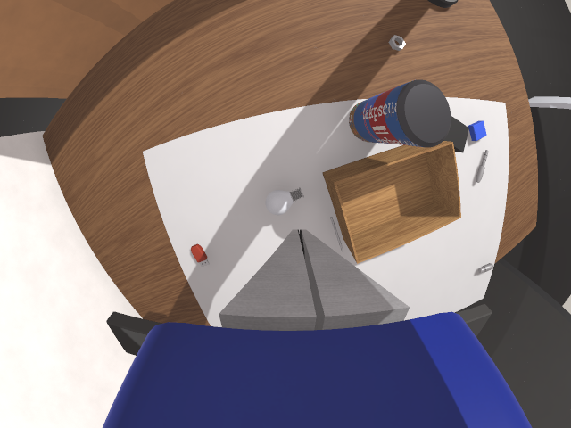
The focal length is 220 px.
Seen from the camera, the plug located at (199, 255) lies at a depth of 30 cm.
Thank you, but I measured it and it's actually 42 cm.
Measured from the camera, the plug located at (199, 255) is 42 cm away.
